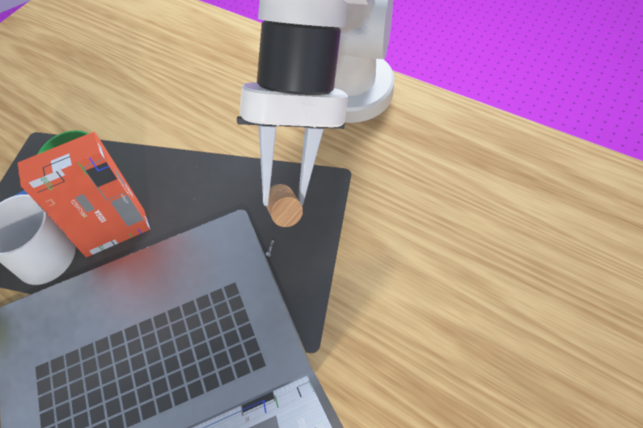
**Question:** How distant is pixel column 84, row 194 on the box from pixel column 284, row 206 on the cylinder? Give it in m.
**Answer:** 0.291 m

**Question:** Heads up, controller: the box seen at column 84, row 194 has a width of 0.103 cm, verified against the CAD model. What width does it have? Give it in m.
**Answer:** 0.103 cm can't be right. It looks like about 0.103 m.

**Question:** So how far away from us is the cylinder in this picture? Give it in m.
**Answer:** 0.506 m

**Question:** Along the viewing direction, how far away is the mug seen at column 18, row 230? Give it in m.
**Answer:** 0.769 m

